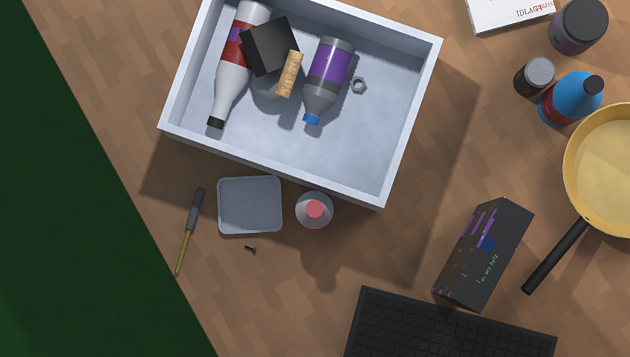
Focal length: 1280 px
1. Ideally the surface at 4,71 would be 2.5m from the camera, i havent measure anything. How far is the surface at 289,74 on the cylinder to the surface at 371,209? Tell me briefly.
Looks like 0.29m.
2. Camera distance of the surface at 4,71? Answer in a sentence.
That's 3.11m.
